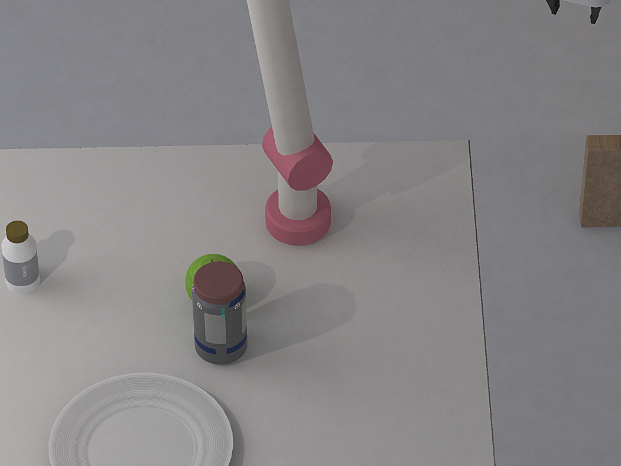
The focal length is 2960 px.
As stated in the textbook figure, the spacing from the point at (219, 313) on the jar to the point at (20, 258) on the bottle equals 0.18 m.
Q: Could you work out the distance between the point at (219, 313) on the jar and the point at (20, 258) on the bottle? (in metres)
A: 0.18
